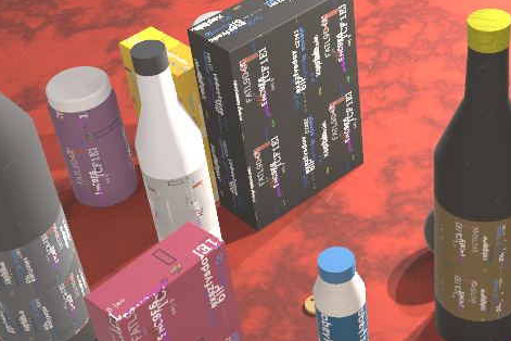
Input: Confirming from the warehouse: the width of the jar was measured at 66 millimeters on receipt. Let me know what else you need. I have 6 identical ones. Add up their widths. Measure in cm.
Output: 39.6
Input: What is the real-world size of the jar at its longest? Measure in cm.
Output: 14.7
